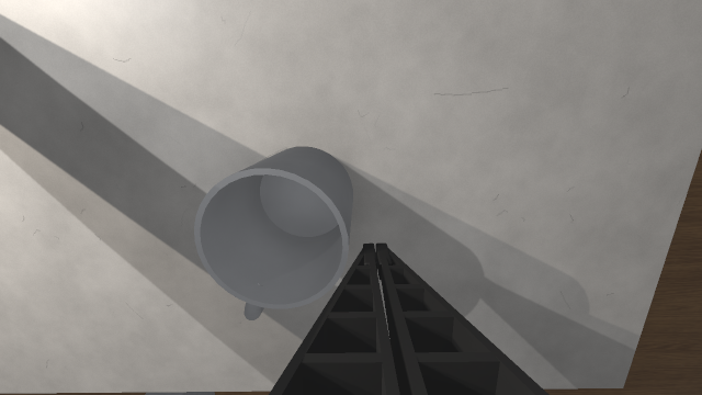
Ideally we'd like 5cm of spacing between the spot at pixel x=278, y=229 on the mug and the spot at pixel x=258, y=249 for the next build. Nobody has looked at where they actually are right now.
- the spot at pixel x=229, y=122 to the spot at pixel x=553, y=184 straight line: 25.1cm
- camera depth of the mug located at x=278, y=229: 21.6cm
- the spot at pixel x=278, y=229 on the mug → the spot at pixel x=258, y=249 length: 3.7cm
